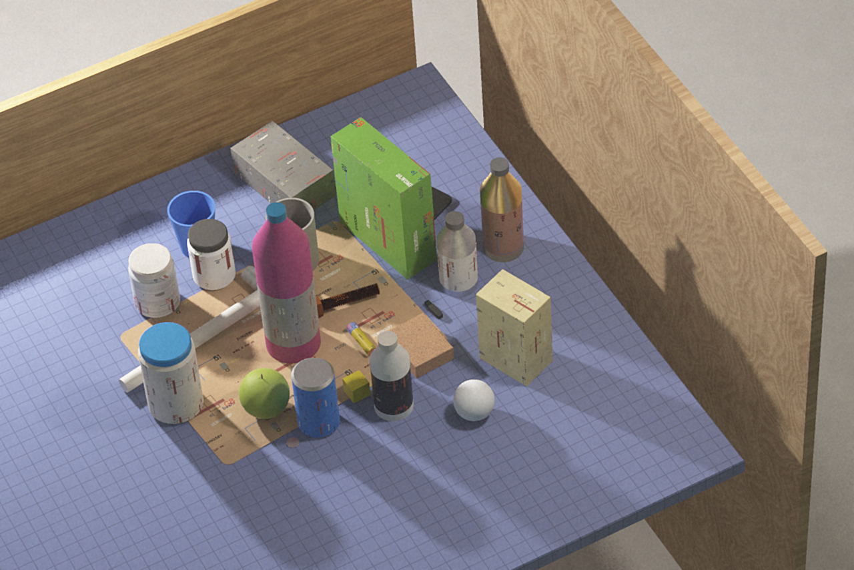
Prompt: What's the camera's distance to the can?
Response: roughly 15.2 ft

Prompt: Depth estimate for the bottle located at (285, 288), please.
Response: roughly 15.3 ft

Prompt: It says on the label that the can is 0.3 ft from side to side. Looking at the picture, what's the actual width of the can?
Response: 0.3 ft

